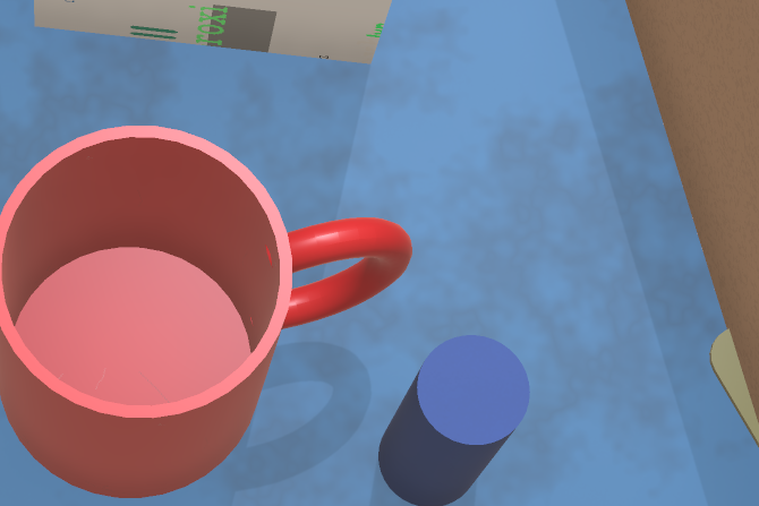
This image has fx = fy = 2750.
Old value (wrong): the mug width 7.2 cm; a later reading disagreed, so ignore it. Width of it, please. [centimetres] 7.7 cm
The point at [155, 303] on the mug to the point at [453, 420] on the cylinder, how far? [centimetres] 11.6 cm
